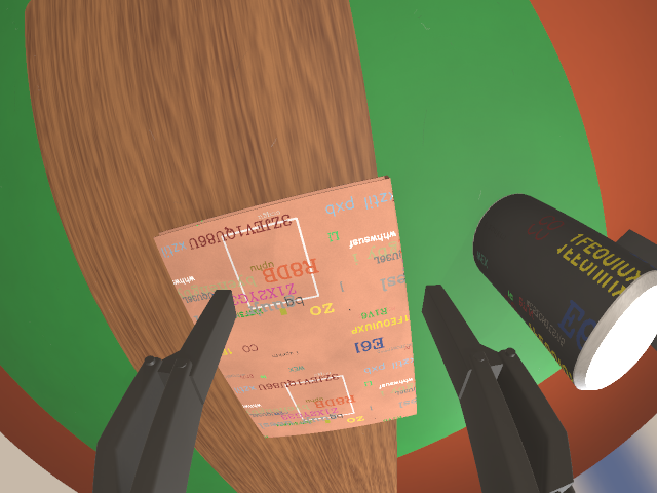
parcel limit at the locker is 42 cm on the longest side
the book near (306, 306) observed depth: 20.3 cm
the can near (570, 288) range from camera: 10.5 cm
